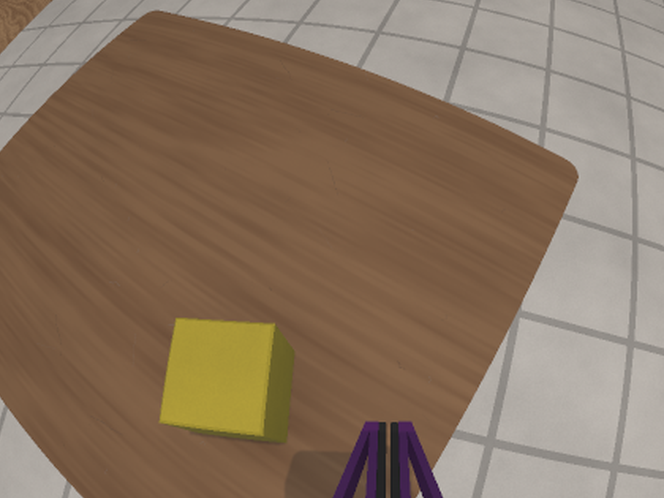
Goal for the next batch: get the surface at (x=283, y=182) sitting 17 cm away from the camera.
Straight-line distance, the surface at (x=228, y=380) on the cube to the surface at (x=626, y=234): 19.4 cm.
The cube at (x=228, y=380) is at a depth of 14.1 cm.
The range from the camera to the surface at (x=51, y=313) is 20.4 cm.
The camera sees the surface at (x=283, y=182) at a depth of 22.2 cm.
